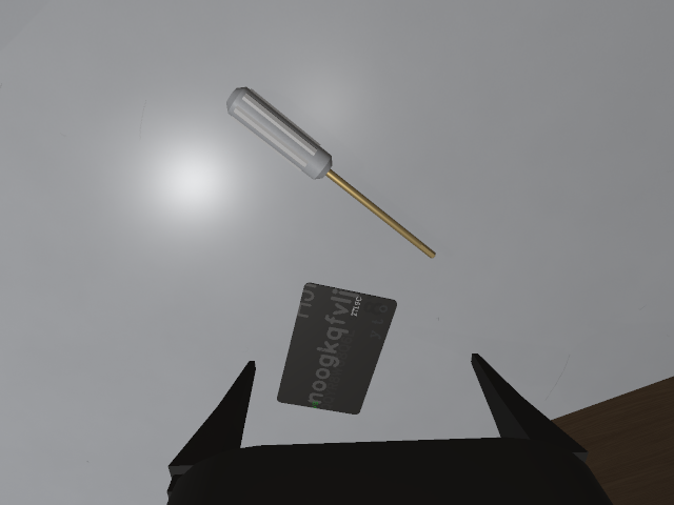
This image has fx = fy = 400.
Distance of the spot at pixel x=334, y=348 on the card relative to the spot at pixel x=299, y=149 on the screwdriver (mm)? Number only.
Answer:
119
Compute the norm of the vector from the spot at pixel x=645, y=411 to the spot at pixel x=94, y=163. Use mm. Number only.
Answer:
1471
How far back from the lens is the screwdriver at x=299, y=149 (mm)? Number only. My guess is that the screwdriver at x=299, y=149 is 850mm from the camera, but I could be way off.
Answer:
177
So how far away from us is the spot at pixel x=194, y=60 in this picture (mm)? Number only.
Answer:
175
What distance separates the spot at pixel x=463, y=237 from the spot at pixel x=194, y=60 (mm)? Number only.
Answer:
156
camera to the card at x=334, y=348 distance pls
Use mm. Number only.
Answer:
235
